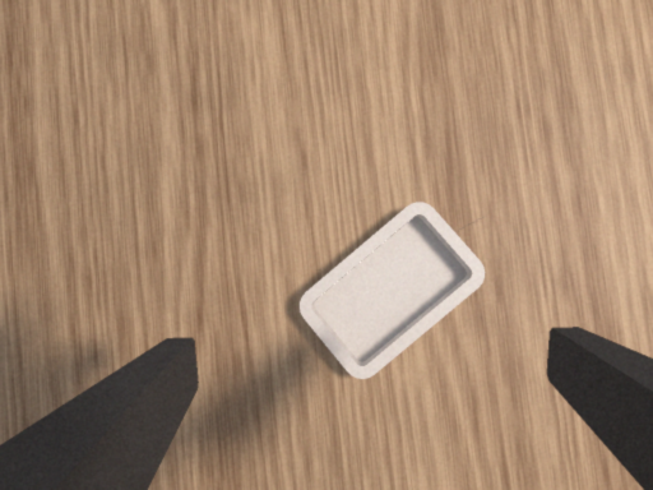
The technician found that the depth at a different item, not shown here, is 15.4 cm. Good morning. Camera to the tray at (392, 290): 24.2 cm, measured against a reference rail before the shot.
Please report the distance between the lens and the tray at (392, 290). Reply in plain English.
That's 24.2 cm.
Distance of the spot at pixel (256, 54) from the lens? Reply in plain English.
Depth: 26 cm.
